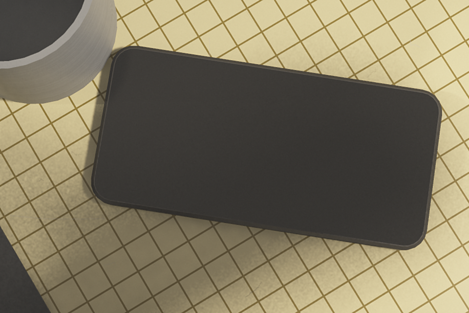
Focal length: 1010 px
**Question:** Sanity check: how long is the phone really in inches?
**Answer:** 6.2 in.

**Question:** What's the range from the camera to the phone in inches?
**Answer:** 18.6 in.

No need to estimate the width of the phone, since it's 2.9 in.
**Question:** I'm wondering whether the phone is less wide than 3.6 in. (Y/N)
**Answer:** Y.

